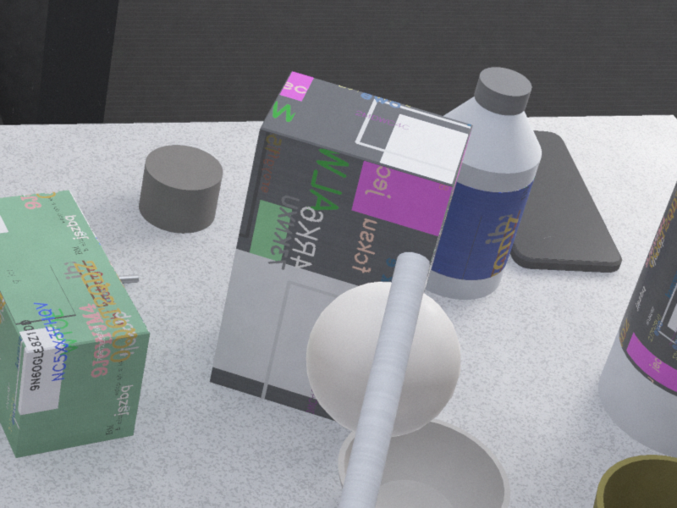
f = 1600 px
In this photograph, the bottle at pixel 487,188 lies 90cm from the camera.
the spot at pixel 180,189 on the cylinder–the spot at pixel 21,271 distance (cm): 16.6
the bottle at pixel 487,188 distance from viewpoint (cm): 90
